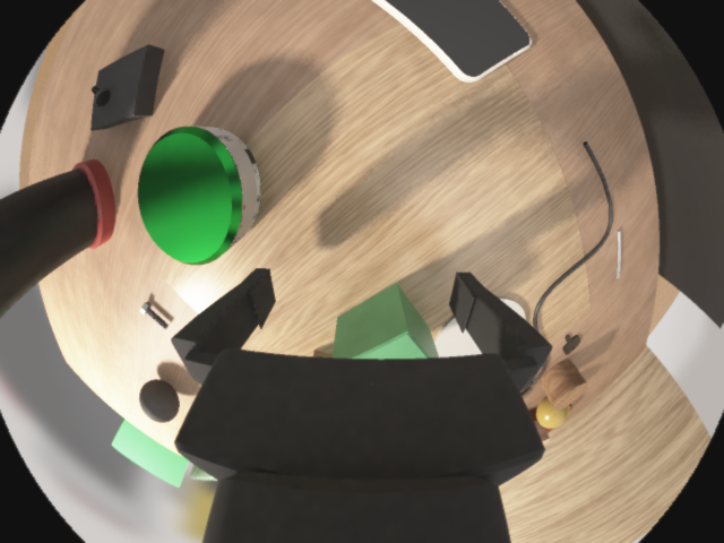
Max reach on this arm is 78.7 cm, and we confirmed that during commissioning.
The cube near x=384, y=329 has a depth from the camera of 13.5 cm.
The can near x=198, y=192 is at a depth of 10.3 cm.
